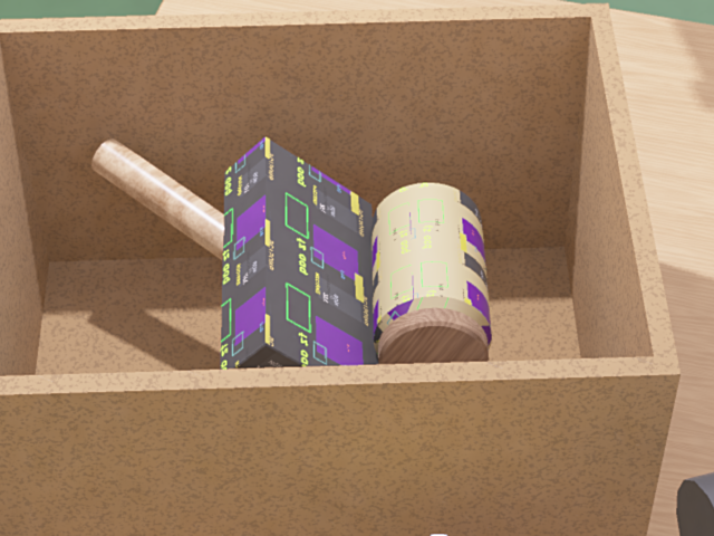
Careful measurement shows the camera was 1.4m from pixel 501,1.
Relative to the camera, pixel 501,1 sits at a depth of 1.4m.
